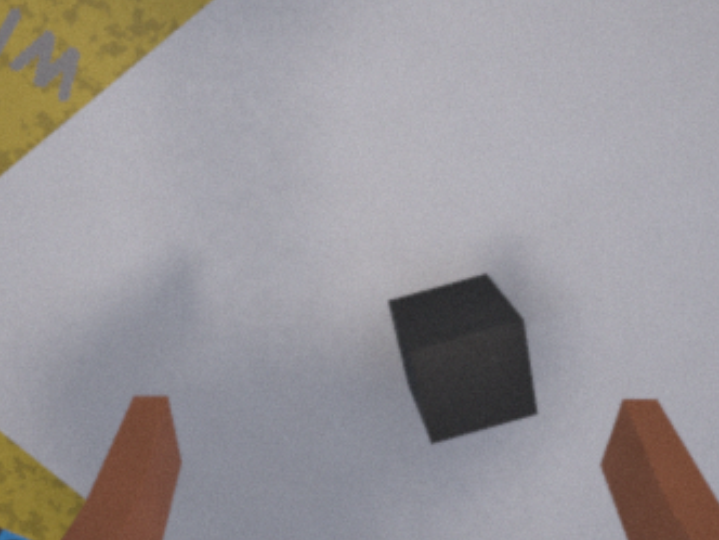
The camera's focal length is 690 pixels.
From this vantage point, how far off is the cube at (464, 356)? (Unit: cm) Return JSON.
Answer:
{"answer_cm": 21.3}
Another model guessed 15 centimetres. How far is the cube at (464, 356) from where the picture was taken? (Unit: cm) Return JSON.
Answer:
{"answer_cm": 21.3}
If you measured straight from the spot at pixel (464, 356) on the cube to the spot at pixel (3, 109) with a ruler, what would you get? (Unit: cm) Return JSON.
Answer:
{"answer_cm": 15.7}
